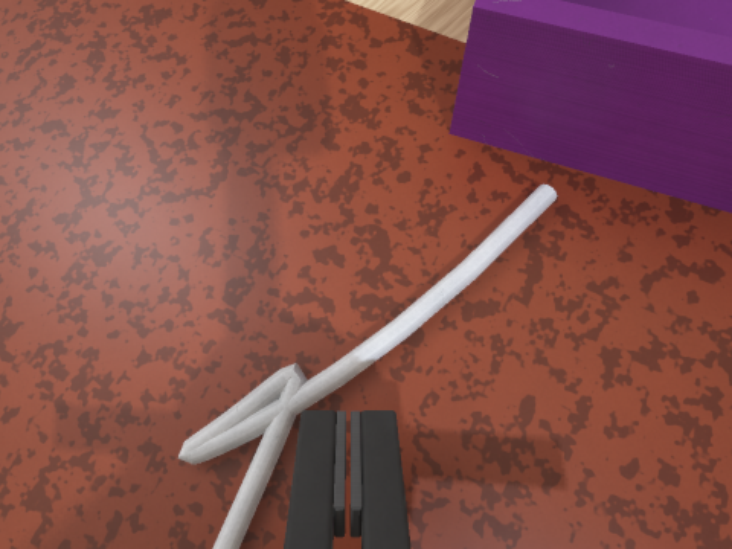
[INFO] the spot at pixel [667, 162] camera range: 13.5cm.
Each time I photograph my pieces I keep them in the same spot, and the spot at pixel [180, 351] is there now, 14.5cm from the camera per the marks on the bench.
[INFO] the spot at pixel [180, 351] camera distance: 14.5cm.
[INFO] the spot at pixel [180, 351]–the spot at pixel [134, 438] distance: 2.8cm.
